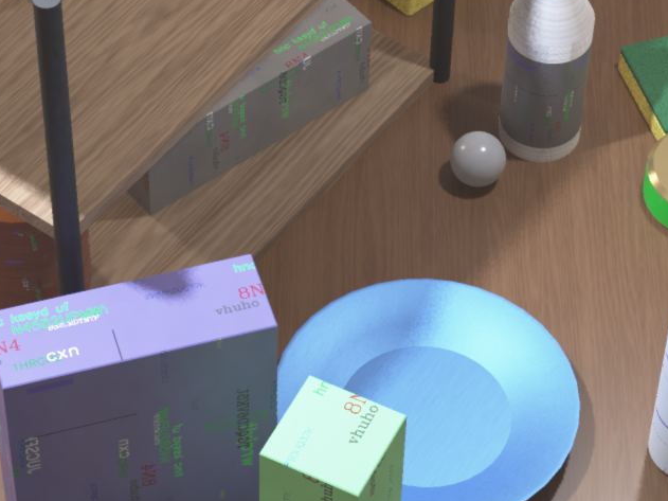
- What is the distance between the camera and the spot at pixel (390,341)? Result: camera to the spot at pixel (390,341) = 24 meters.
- I think there's been a mix-up: it looks like 1.86 meters, not 24 meters.
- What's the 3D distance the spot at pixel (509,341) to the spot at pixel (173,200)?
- 0.26 meters.
